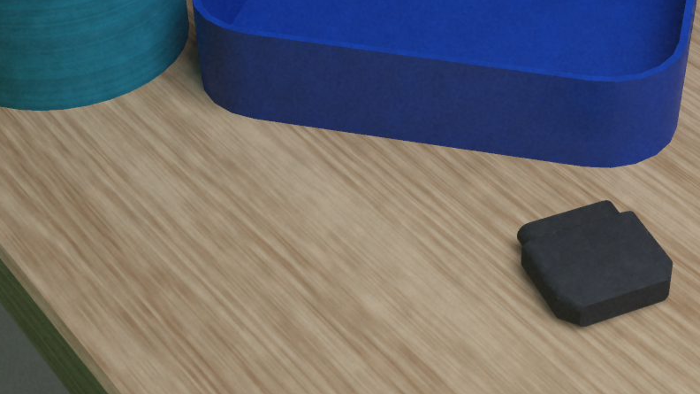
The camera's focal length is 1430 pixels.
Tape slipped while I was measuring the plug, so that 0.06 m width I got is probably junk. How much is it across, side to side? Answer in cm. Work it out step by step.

Distance ≈ 39.0 cm
Endpoints: (532, 282), (657, 242)
Span in pixels = √((657 − 532)² + (282 − 242)²) = 131 px
True span = distance × span in pixels ÷ focal length = 39.0 × 131 ÷ 1430 = 3.6 cm
